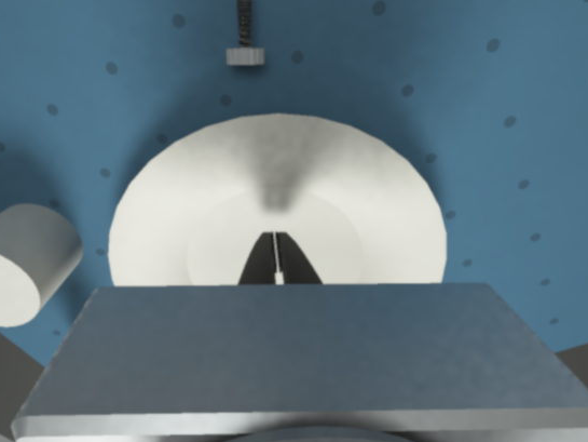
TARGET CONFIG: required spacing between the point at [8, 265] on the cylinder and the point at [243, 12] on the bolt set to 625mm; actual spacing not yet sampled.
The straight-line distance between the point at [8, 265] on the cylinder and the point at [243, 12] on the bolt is 136mm.
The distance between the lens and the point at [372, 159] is 133mm.
